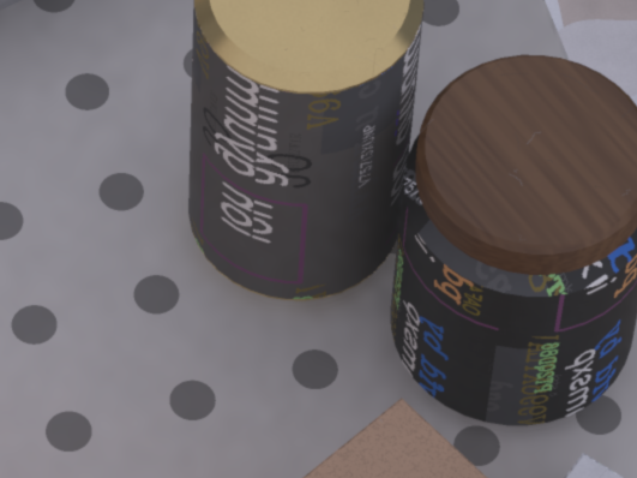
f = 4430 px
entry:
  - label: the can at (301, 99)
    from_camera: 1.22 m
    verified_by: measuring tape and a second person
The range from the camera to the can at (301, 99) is 1.22 m.
